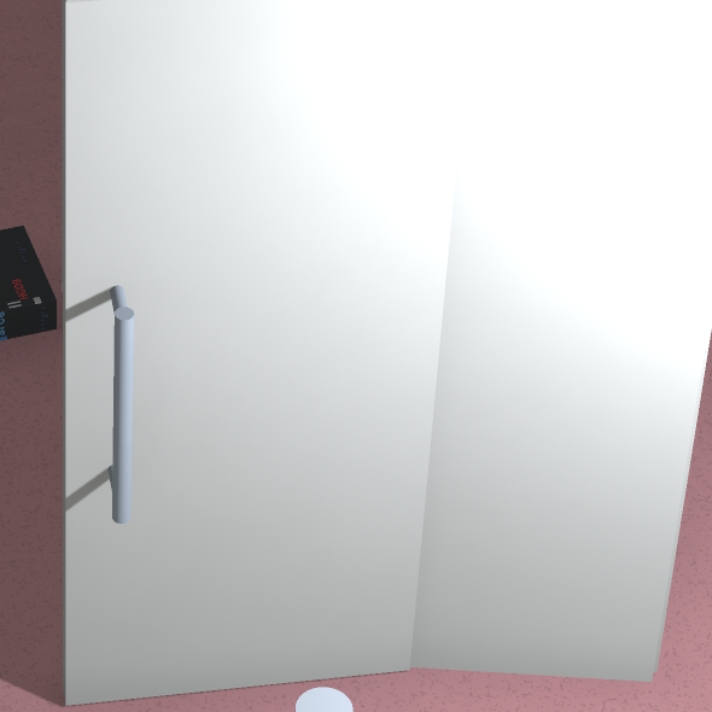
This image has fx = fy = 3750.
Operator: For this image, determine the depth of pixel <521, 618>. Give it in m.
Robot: 2.35 m.
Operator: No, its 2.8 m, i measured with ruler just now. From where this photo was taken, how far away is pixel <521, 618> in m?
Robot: 2.8 m.
